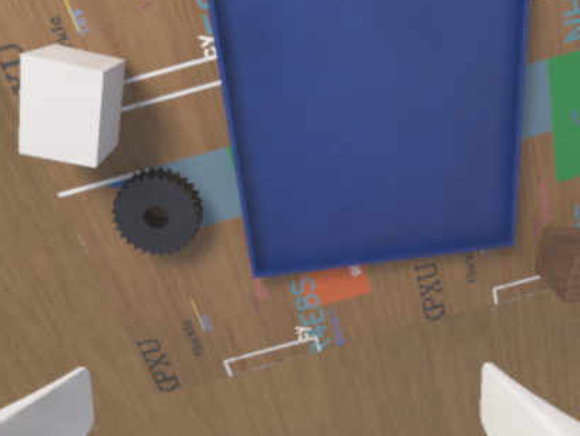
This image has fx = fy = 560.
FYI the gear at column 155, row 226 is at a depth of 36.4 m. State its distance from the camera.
I think there's been a mix-up: it looks like 36.4 centimeters, not 36.4 m.
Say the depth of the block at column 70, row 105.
30.1 centimeters
